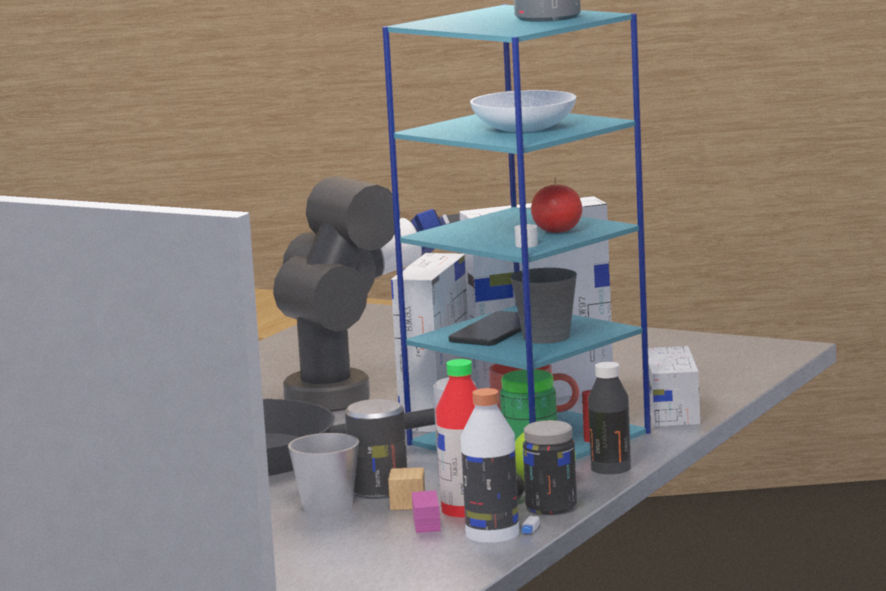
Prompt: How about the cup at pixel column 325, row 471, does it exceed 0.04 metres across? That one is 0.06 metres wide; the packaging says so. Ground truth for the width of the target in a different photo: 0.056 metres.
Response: yes

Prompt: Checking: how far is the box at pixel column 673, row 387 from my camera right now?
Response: 2.71 metres

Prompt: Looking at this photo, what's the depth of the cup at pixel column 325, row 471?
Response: 2.47 metres

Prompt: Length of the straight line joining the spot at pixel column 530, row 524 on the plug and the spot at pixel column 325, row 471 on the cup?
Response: 0.22 metres

